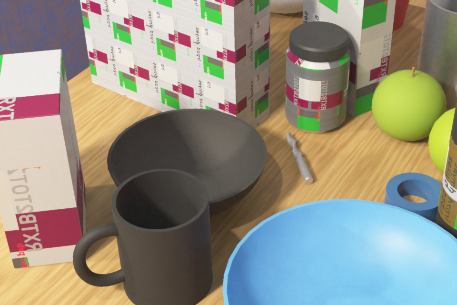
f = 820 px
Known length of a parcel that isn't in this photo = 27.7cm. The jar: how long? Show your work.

Depth ≈ 81.4 cm
Opposite edges: (313, 132), (320, 21)
Apparent size = √((320 - 313)² + (132 - 21)²) = 111 px
Real size = depth · apparent size / focal length = 81.4 · 111 / 820 = 11.0 cm
